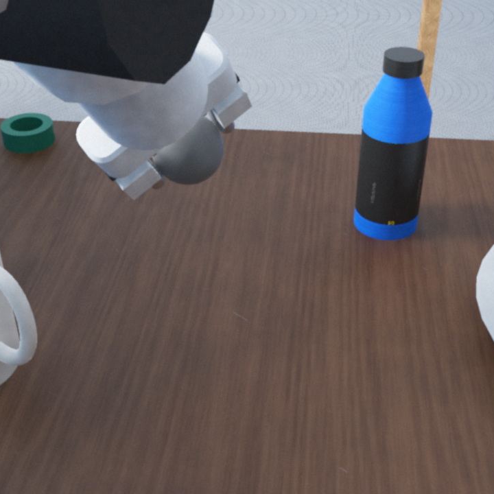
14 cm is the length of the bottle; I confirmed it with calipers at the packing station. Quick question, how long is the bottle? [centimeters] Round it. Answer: 14
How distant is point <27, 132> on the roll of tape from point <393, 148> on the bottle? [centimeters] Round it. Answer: 33
